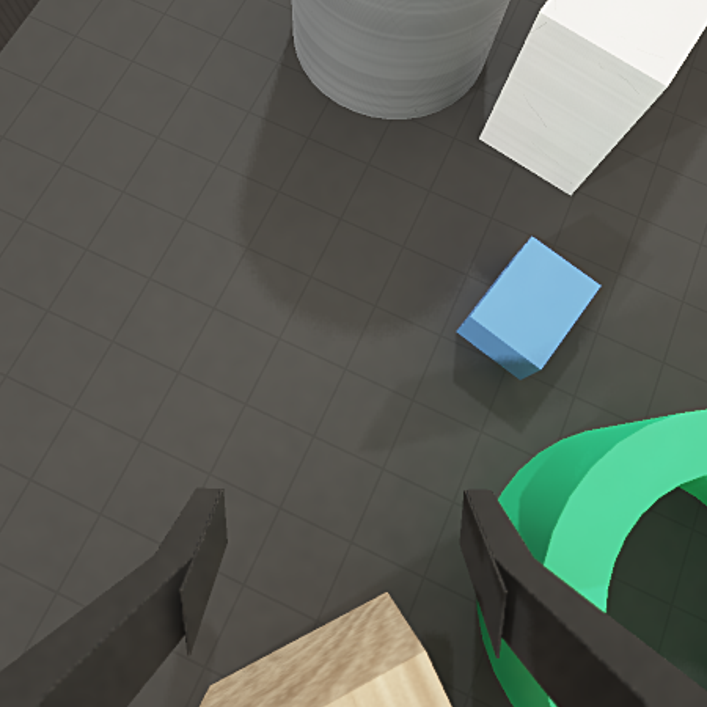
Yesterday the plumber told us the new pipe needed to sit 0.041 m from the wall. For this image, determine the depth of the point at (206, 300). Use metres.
0.183 m

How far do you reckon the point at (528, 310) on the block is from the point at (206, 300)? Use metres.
0.109 m

